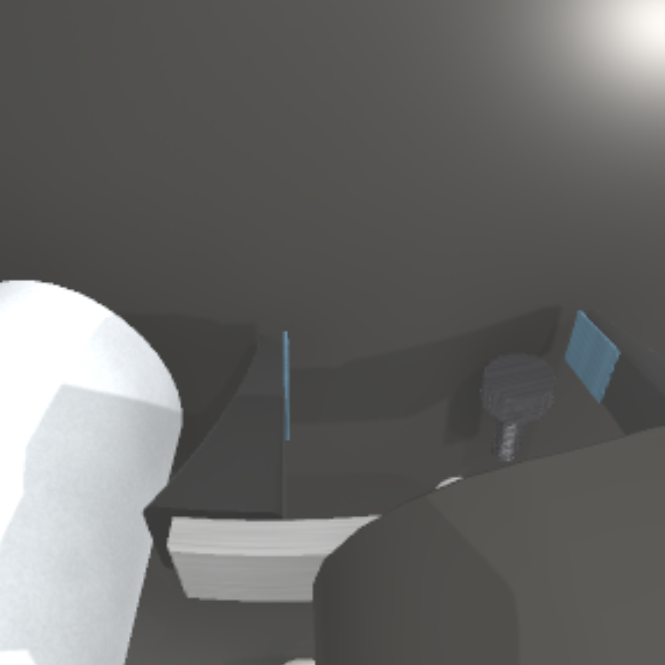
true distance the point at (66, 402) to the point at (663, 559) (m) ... 0.092
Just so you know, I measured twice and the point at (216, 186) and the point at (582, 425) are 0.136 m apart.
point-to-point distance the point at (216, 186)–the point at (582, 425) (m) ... 0.136
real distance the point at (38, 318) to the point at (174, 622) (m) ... 0.191
